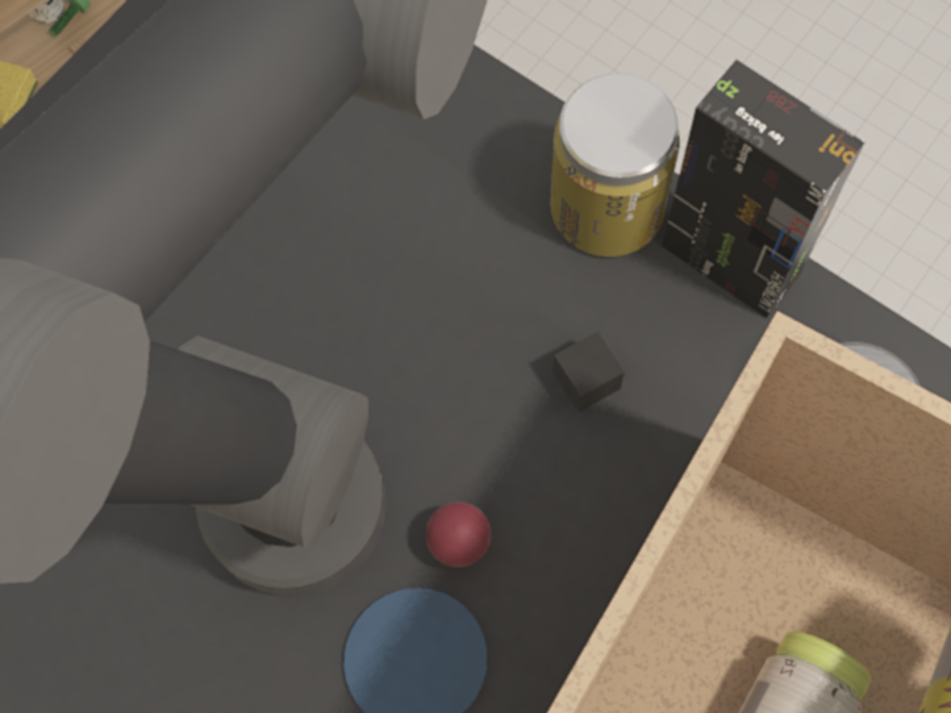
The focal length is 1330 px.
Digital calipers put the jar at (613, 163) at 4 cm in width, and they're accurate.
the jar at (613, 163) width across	4 cm.
